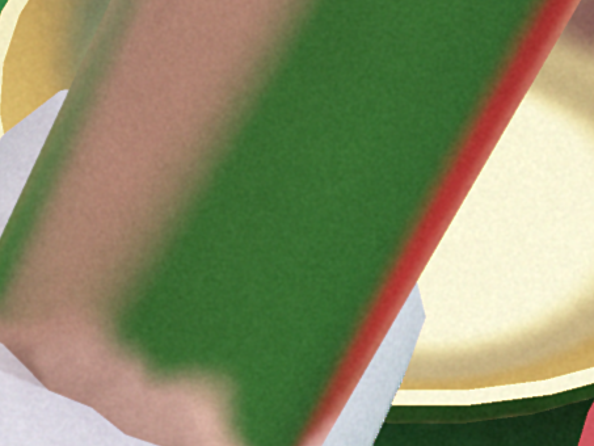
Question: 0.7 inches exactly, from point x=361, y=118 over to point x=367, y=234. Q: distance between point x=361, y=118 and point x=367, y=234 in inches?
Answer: 0.7

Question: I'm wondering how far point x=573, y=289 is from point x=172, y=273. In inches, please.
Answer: 11.3

